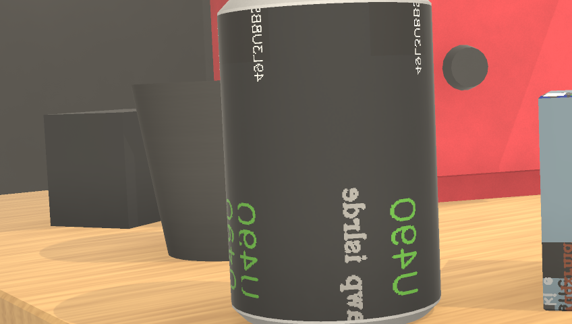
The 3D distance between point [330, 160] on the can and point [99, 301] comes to 12.6 cm.
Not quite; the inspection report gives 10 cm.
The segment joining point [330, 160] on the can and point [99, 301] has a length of 10 cm.
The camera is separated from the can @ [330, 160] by 24.6 cm.
